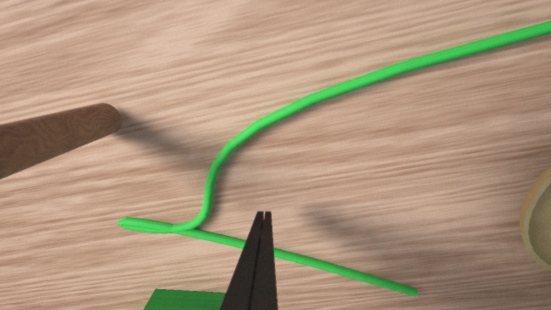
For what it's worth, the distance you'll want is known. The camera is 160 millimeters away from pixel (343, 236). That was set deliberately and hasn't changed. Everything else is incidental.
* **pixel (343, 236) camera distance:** 160 millimeters
